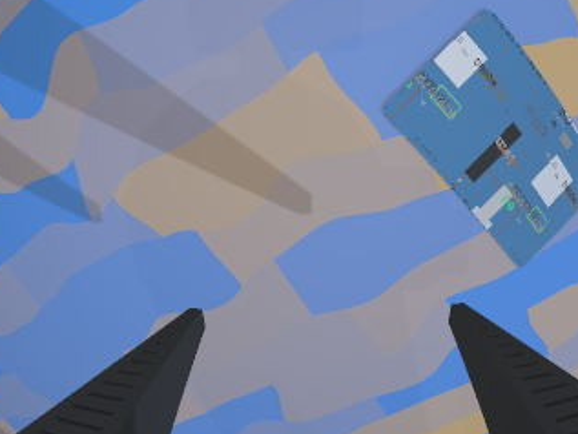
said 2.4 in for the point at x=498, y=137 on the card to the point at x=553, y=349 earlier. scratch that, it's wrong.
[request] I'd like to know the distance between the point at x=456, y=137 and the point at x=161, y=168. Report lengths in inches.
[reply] 4
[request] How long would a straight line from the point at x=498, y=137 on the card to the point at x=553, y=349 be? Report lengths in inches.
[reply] 4.5
